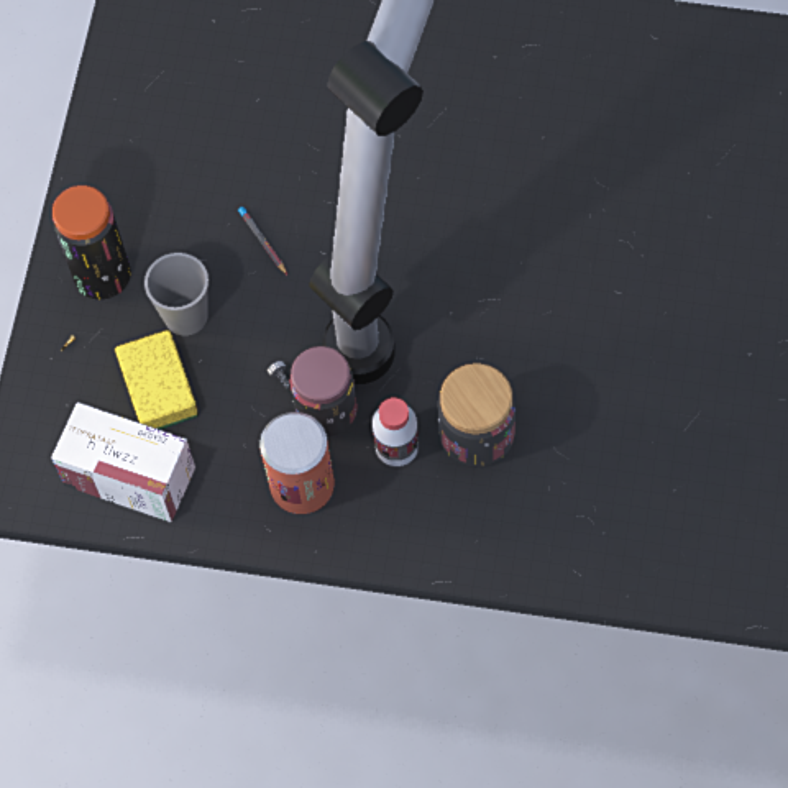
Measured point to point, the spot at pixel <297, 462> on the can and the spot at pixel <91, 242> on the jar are 0.32m apart.
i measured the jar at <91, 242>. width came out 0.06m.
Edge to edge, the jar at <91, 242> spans 0.06m.
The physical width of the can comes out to 0.06m.
